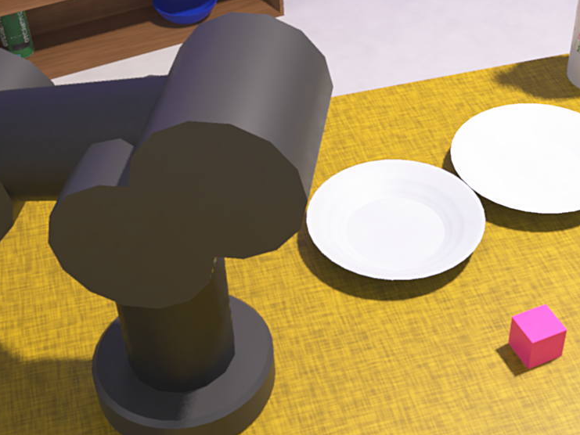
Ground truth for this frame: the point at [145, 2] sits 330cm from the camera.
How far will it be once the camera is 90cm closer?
240cm
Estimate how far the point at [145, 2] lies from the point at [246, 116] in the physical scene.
263cm
